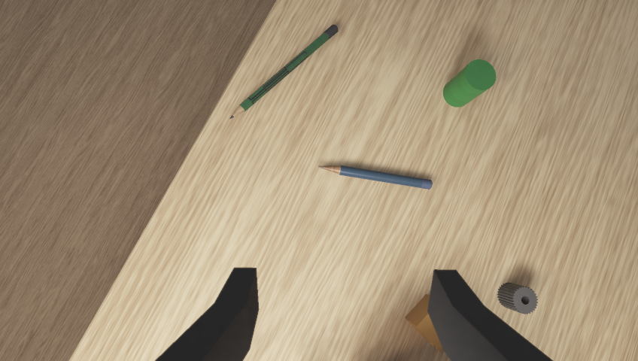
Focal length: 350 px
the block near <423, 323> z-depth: 29 centimetres
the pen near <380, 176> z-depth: 33 centimetres
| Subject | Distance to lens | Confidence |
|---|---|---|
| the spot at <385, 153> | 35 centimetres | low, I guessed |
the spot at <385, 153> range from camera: 34 centimetres
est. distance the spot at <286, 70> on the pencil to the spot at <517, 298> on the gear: 30 centimetres
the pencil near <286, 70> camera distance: 33 centimetres
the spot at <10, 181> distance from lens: 103 centimetres
